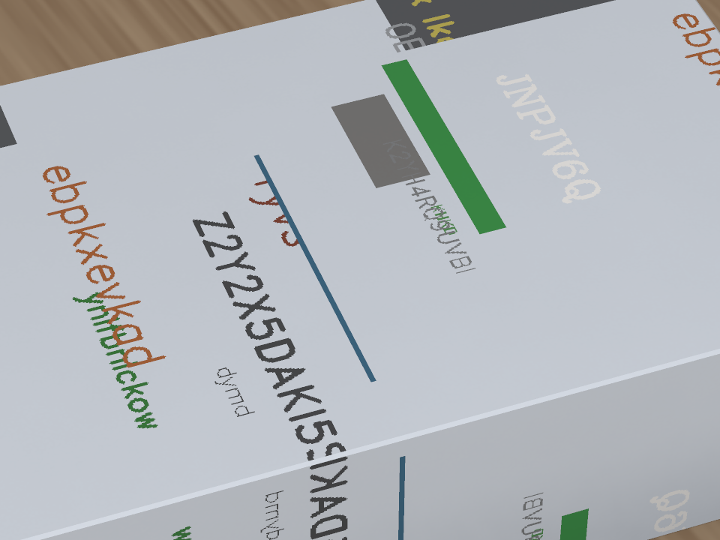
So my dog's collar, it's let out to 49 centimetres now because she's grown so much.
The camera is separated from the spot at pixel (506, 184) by 72 centimetres.
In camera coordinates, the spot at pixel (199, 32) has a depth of 86 centimetres.
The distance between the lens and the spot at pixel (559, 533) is 71 centimetres.
